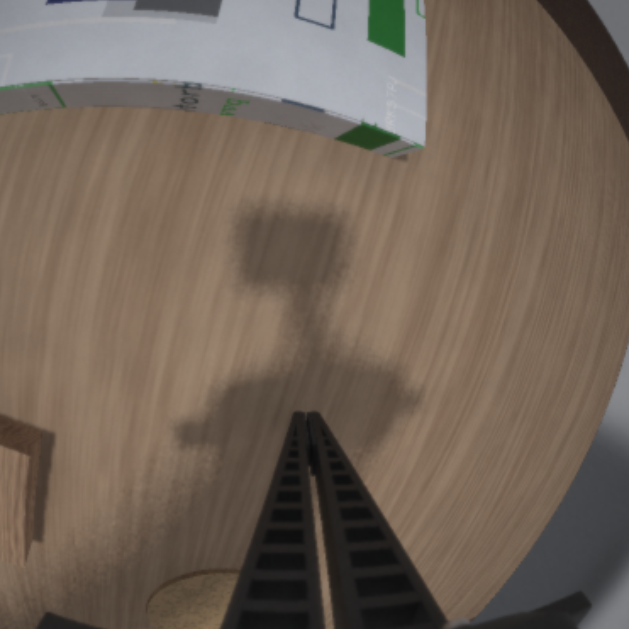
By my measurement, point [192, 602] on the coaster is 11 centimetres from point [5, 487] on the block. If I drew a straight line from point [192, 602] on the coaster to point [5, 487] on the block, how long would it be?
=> From what you told me, 11 centimetres.
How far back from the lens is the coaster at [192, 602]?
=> The camera is 12 centimetres from the coaster at [192, 602].
